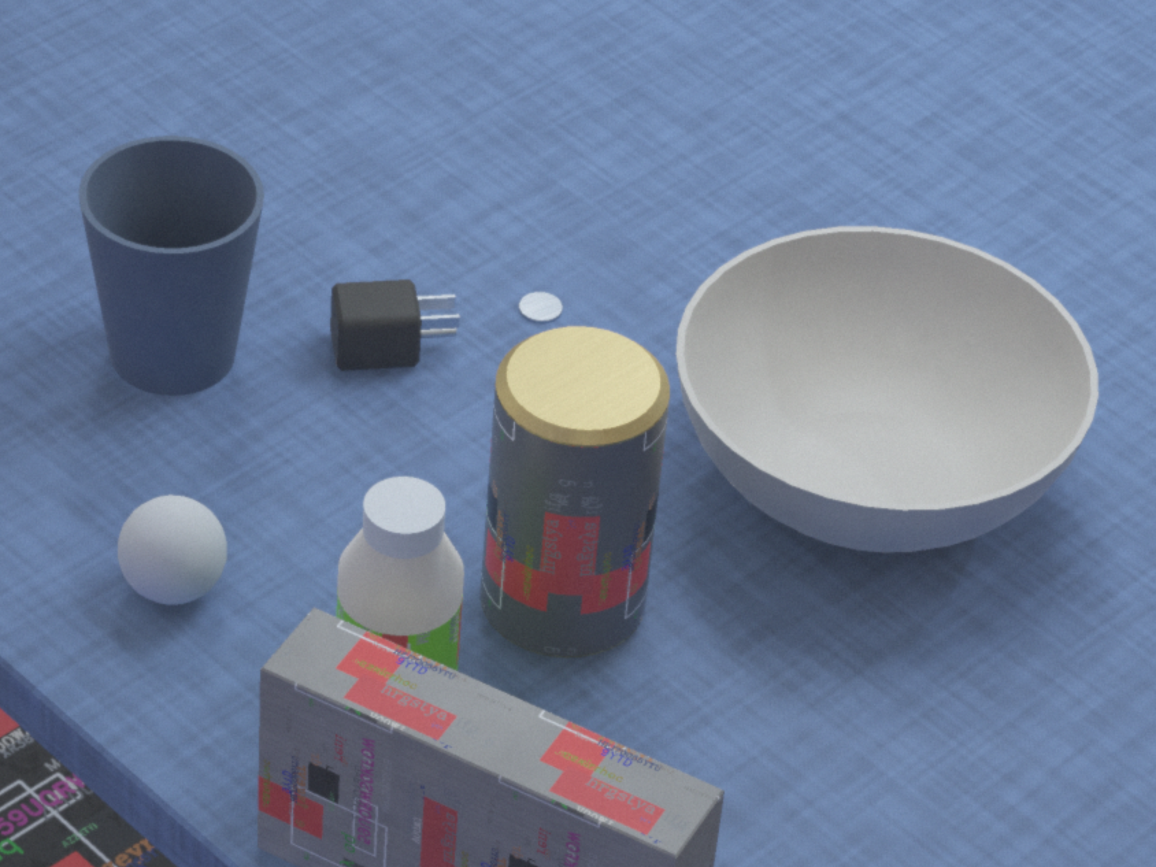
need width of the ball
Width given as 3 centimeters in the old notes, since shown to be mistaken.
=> Something like 4 centimeters.
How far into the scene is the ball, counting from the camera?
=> Roughly 149 centimeters from the viewpoint.
